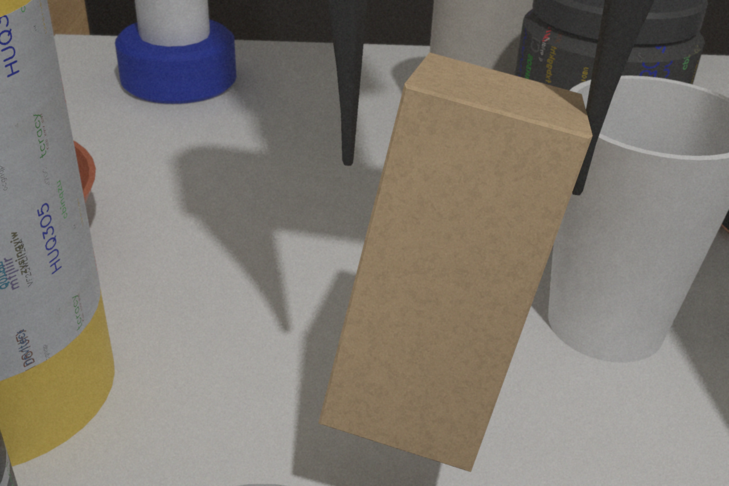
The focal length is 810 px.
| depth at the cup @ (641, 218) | 293 mm. |
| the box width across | 46 mm. |
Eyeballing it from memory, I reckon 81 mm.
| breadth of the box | 46 mm. |
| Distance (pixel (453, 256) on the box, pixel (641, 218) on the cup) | 115 mm. |
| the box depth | 210 mm. |
